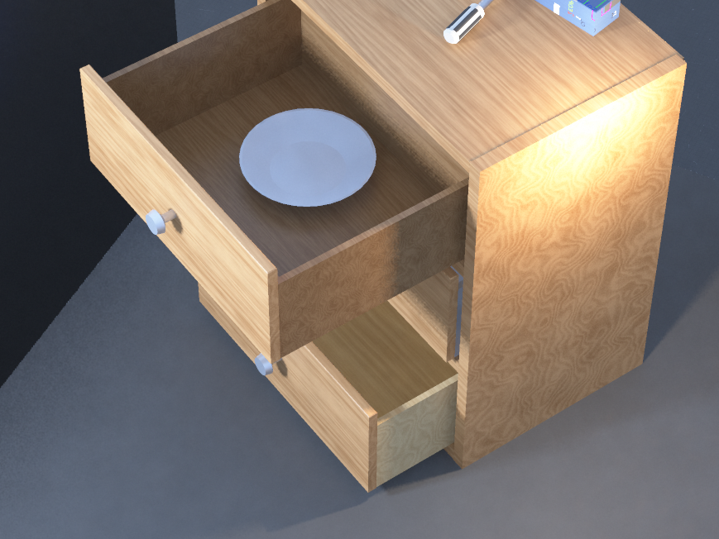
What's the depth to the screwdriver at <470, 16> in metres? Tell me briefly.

I'd say 2.57 metres.

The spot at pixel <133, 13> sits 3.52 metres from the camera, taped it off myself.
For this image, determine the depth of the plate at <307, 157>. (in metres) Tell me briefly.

It's 2.83 metres away.

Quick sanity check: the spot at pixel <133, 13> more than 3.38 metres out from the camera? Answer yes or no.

Yes

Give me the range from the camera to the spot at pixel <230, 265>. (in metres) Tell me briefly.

That's 2.6 metres.

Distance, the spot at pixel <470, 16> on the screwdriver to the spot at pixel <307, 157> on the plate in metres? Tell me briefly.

I get 0.27 metres.

